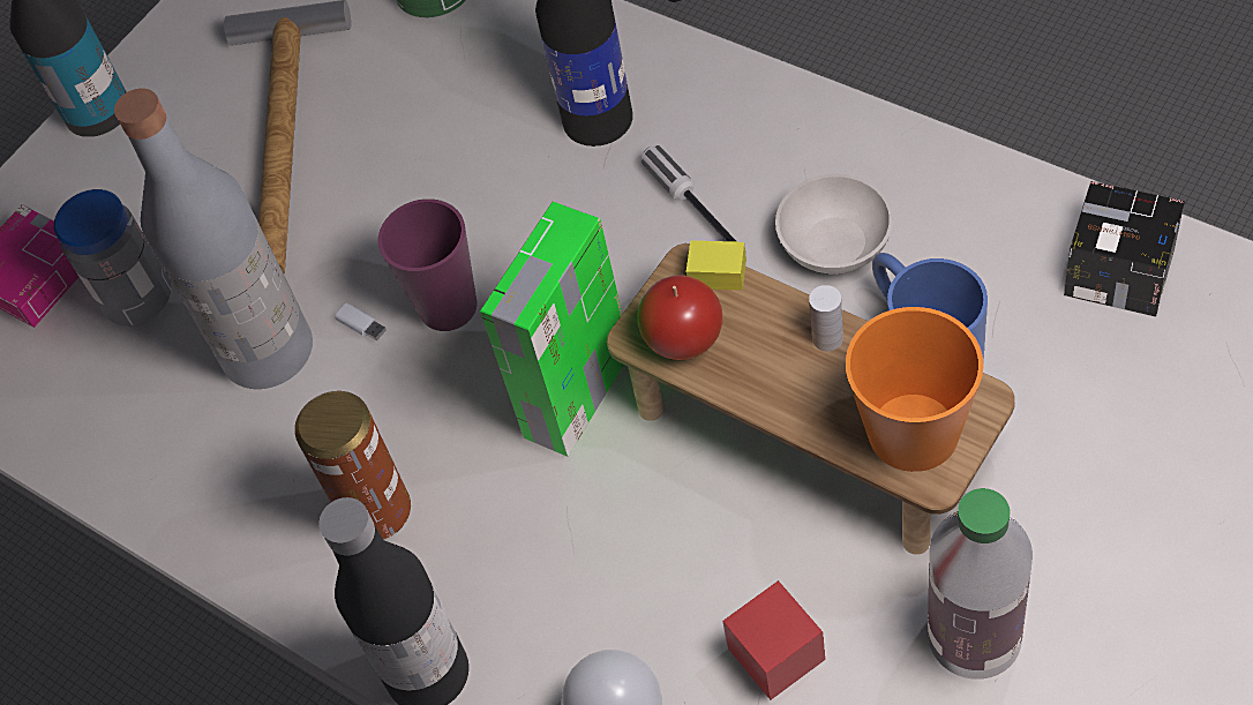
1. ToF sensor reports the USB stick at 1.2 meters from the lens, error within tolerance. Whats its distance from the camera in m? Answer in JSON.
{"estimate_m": 1.2}
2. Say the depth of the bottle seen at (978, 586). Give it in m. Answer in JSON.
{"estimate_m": 0.92}
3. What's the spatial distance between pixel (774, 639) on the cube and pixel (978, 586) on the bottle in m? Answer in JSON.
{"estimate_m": 0.13}
